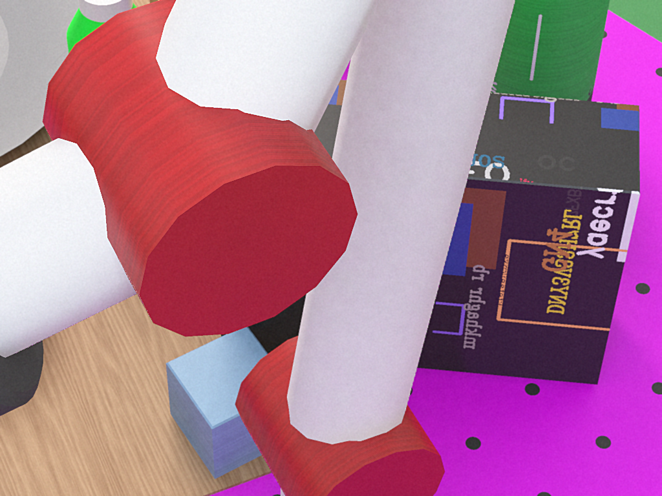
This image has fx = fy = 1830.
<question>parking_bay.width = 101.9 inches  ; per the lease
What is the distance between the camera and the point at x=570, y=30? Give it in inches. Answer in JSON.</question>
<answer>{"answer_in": 39.7}</answer>
